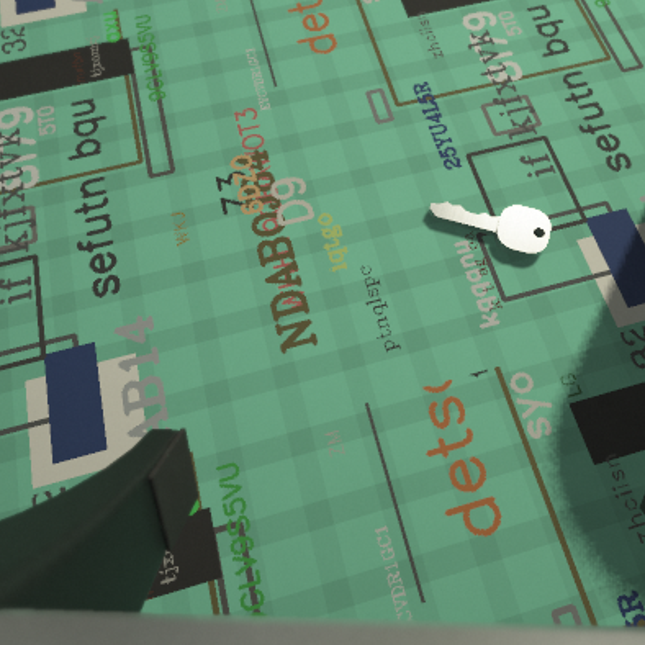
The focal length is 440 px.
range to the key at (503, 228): 15.2cm.
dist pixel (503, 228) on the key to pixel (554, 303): 3.2cm.
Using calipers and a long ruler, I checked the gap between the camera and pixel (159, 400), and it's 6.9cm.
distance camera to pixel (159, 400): 6.9cm.
